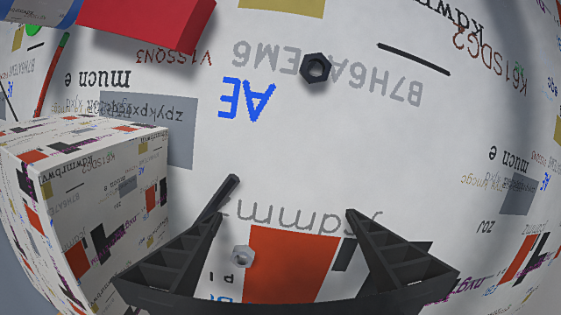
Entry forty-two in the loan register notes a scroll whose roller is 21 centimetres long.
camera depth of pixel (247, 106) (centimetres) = 12.4
